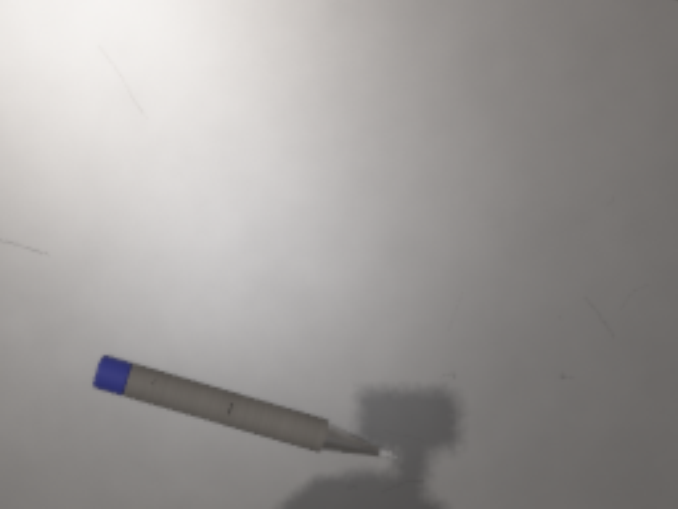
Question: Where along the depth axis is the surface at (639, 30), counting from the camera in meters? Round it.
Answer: 0.37 meters

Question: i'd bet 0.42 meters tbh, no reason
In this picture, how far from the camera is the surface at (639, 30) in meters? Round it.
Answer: 0.37 meters

